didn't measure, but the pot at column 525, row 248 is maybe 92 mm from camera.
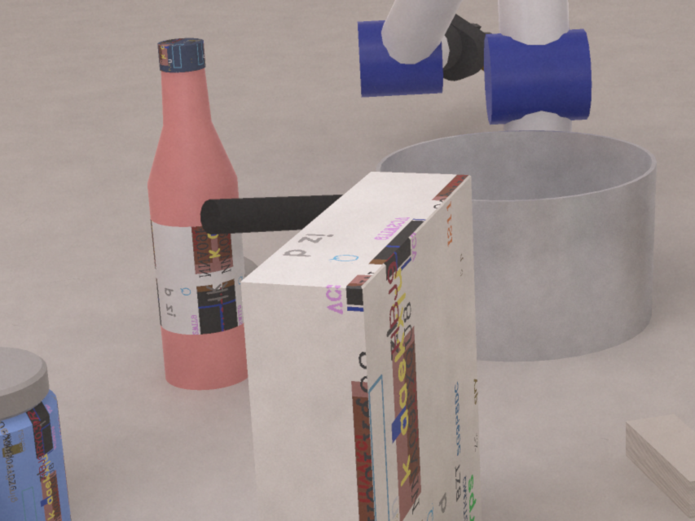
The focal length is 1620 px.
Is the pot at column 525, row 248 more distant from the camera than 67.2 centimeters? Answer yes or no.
Yes
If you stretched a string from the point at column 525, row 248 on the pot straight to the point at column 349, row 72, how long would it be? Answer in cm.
105.5
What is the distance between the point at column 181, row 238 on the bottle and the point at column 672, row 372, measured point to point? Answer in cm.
33.7
